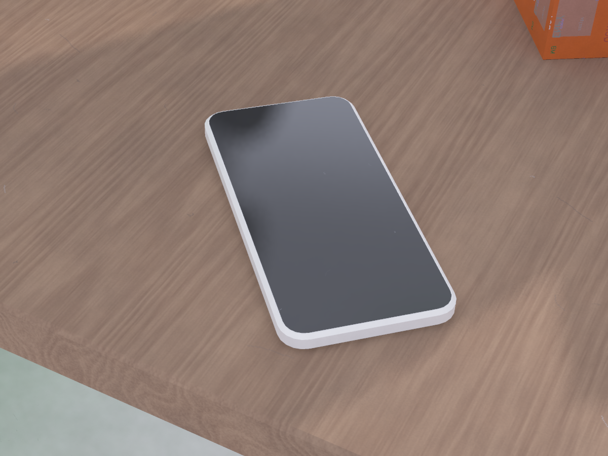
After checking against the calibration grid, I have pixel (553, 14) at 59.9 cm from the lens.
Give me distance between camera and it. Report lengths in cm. 59.9
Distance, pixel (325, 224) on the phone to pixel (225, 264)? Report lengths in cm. 4.7
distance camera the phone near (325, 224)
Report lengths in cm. 49.8
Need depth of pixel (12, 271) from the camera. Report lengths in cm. 48.2
